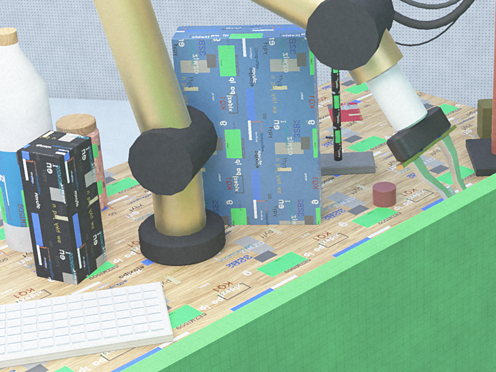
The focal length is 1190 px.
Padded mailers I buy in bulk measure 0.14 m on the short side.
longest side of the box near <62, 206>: 0.2 m
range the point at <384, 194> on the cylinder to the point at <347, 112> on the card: 0.38 m
